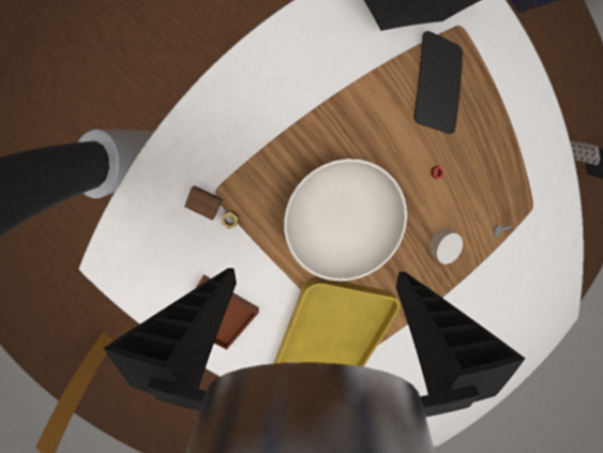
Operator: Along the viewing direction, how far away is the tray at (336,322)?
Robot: 36.7 cm
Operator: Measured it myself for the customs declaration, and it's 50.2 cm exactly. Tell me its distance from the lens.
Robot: 50.2 cm
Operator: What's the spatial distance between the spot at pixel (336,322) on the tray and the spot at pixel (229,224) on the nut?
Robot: 29.8 cm
